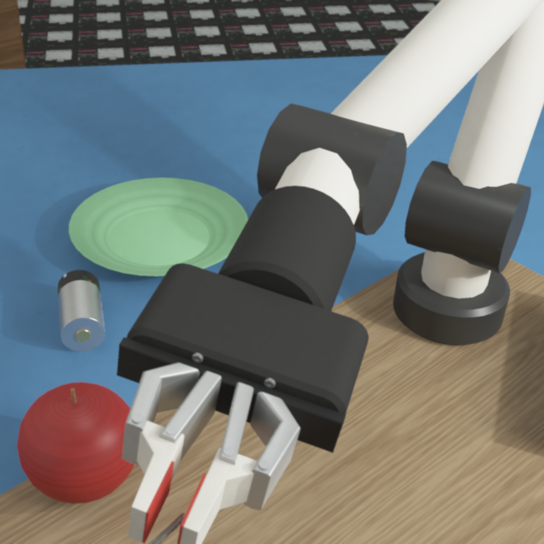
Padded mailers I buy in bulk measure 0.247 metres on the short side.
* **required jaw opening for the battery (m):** 0.031
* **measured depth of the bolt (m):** 0.332
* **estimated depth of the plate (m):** 0.788
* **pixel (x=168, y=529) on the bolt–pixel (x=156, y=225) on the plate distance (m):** 0.479
